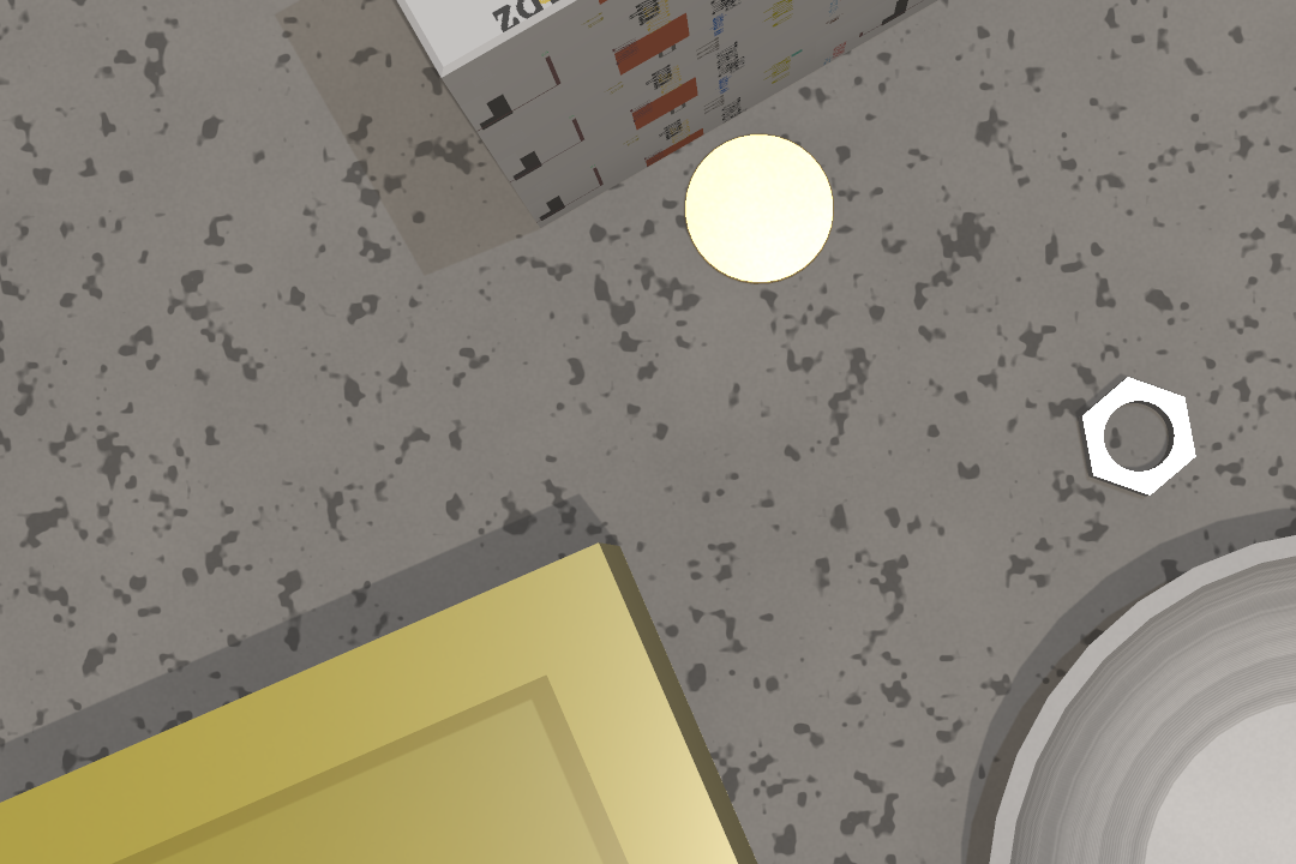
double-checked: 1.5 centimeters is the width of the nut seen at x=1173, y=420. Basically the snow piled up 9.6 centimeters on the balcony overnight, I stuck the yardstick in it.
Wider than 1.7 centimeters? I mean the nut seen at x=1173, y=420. no
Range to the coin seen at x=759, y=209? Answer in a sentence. The camera is separated from the coin seen at x=759, y=209 by 47.1 centimeters.
